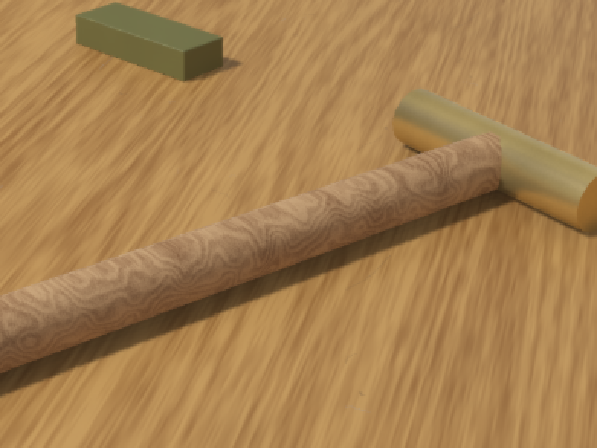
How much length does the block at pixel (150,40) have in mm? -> About 84 millimetres.
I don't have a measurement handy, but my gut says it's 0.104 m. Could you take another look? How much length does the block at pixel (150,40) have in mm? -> My estimate is 84 millimetres.
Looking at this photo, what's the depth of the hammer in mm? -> Its depth is about 565 millimetres.
